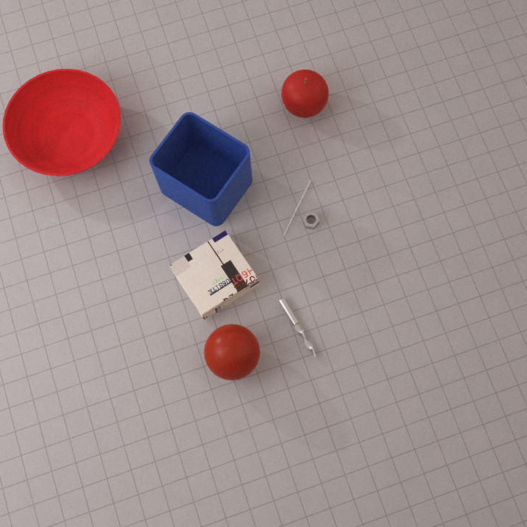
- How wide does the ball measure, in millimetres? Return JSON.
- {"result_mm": 65}
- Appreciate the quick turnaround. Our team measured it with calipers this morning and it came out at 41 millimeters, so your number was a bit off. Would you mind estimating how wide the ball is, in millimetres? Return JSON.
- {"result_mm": 41}
